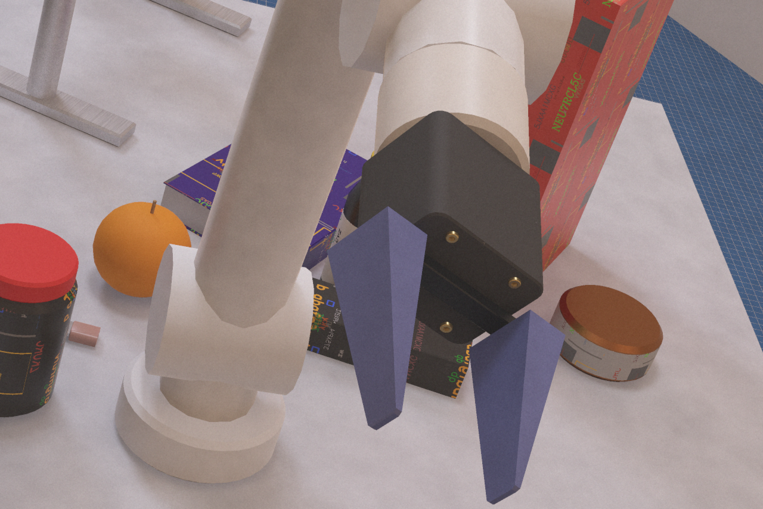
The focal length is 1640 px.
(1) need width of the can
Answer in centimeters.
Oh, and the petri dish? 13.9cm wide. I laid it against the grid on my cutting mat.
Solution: 8.3 cm
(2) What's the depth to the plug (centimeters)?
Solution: 110.1 cm
